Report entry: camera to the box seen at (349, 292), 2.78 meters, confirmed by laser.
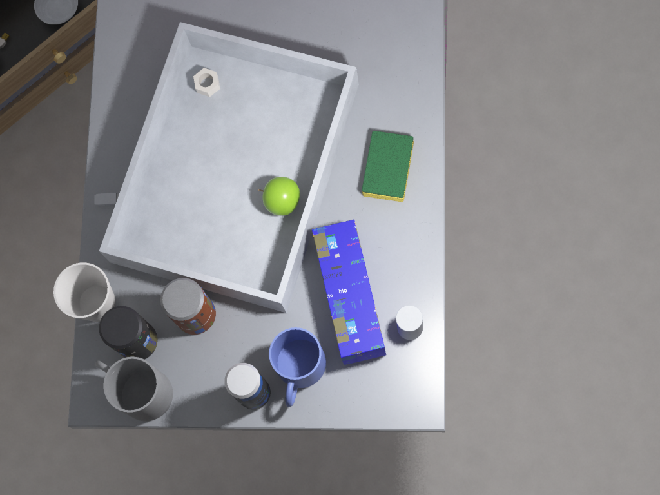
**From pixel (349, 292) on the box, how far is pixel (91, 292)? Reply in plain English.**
0.59 meters

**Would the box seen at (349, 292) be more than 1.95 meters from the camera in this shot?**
yes

